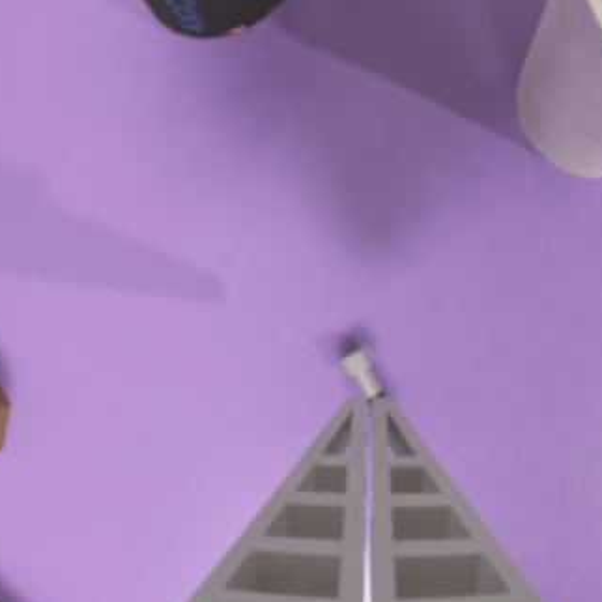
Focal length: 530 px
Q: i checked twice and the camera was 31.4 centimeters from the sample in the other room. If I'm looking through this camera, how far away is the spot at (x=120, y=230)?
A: 16.1 centimeters.
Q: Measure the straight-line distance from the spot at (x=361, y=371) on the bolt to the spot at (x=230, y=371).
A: 4 centimeters.
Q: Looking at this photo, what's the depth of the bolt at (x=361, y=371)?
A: 14.6 centimeters.
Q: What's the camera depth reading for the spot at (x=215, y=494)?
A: 15.9 centimeters.
